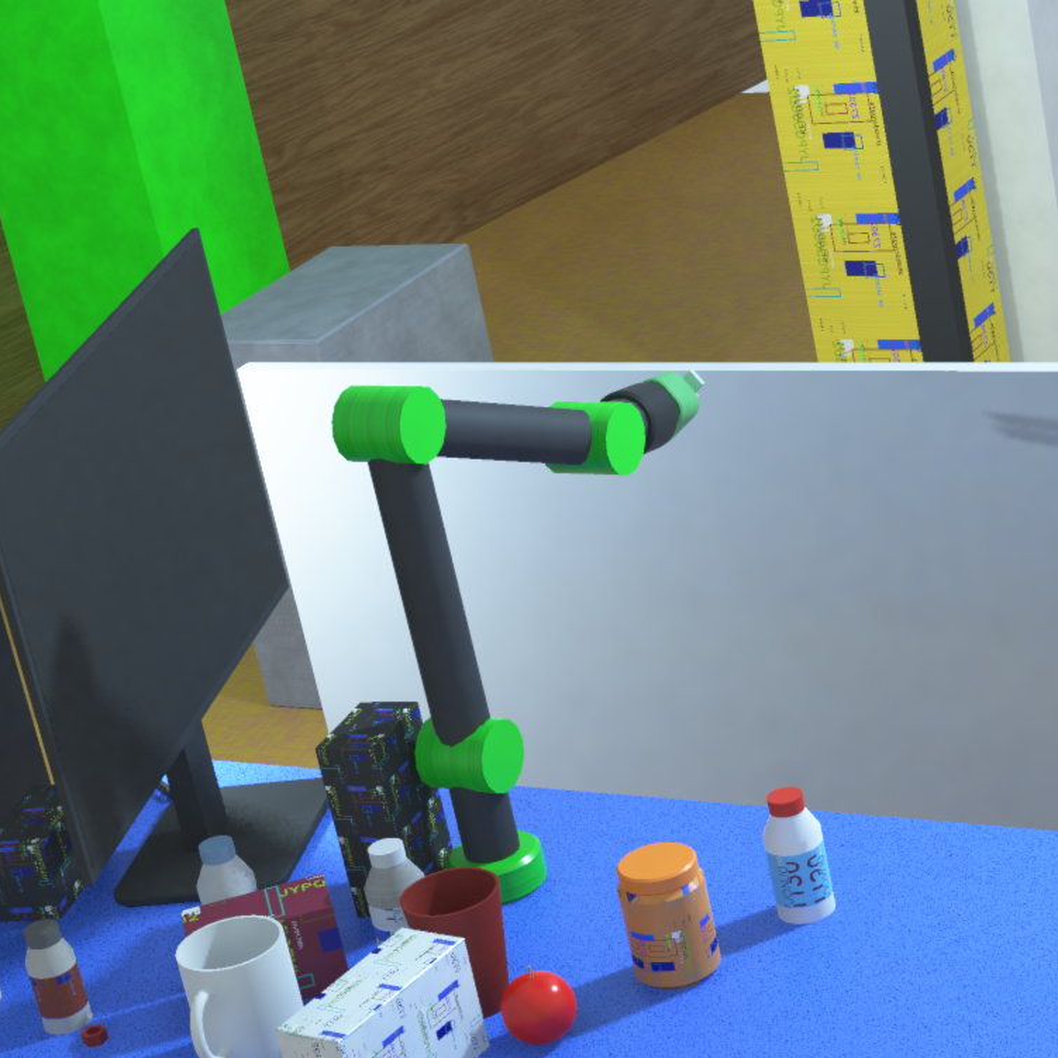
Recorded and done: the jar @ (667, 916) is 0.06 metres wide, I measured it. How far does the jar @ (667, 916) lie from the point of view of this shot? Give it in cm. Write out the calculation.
Physical span = 6.0 cm (your figure)
Edge pixels: (624, 925), (709, 907)
Span in the image = sqrt((709 - 624)**2 + (925 - 907)**2) = 87 px
Focal length ~ 3310 px
Distance from the camera = focal length * physical span / span in the image = 3310 * 6.0 / 87 = 228.3 cm
